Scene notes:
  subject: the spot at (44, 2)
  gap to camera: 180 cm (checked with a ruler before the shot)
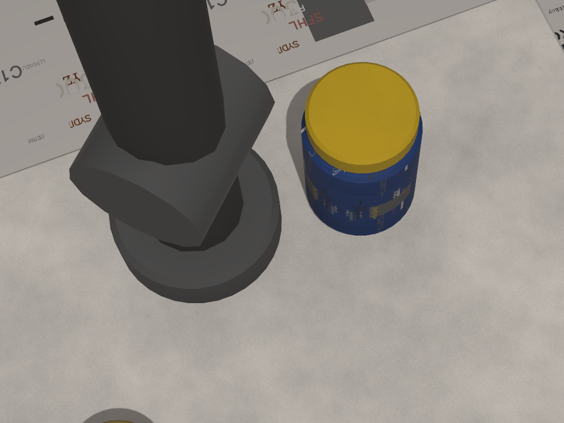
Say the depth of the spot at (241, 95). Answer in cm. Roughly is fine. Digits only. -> 67
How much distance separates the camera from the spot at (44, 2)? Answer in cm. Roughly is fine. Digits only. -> 180
